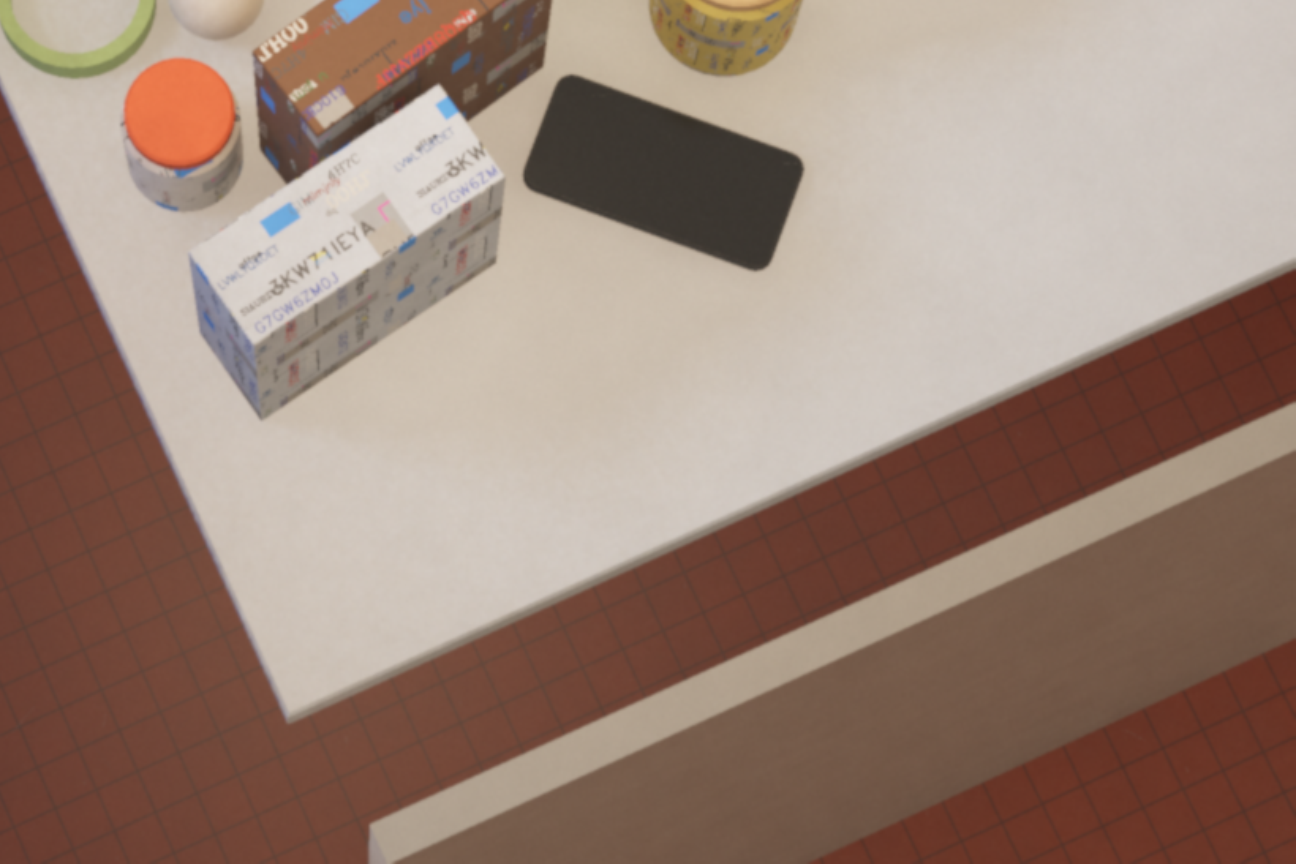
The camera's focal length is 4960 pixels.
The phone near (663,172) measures 0.07 m across.
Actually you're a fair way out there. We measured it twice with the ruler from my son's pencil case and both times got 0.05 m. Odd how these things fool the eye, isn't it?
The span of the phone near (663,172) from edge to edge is 0.05 m.
